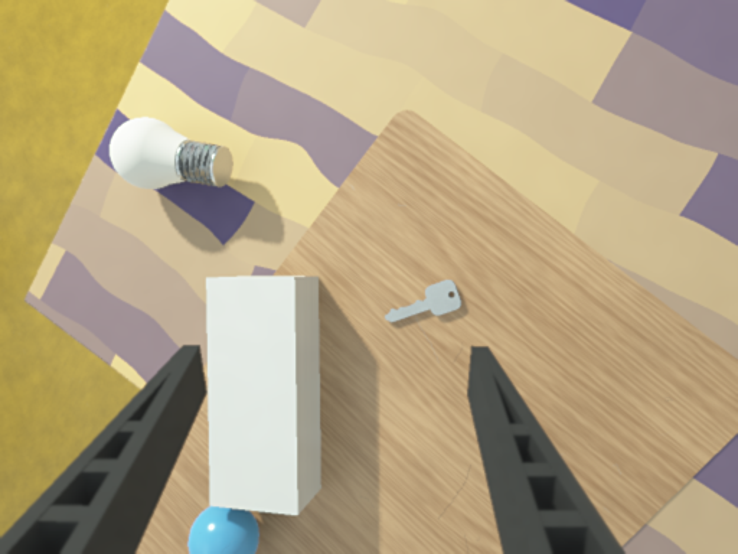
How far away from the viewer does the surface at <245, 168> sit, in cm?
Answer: 36.3
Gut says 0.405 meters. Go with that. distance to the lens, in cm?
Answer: 36.3
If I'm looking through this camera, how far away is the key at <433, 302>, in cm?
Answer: 32.9
